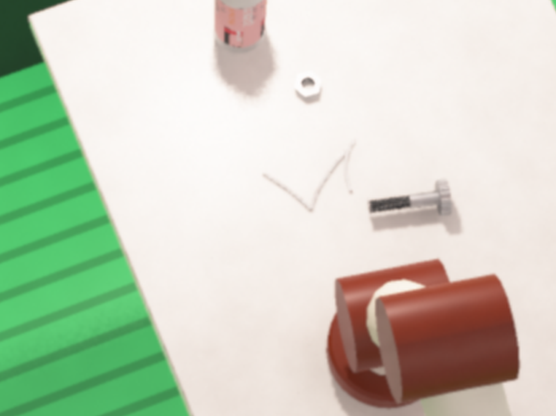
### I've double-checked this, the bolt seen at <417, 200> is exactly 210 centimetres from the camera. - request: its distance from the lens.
210 centimetres

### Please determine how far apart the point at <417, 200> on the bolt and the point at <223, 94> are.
approximately 24 centimetres

